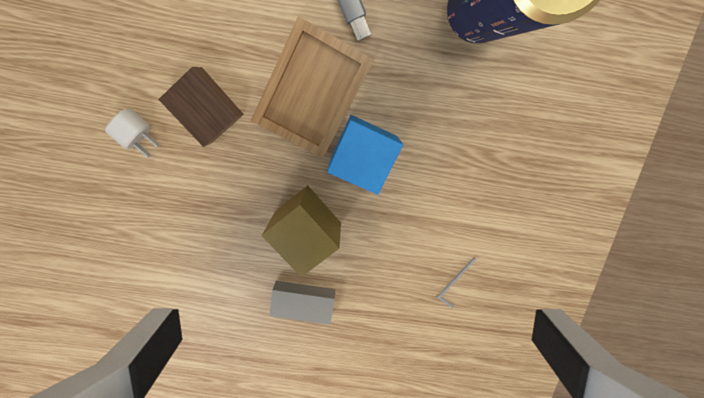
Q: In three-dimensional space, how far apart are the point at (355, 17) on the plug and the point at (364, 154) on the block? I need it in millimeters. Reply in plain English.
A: It's about 106mm.
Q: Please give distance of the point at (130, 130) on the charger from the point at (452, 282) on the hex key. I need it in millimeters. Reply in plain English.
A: 318mm
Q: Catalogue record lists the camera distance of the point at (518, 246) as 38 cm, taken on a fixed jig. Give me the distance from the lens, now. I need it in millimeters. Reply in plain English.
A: 380mm from the camera.
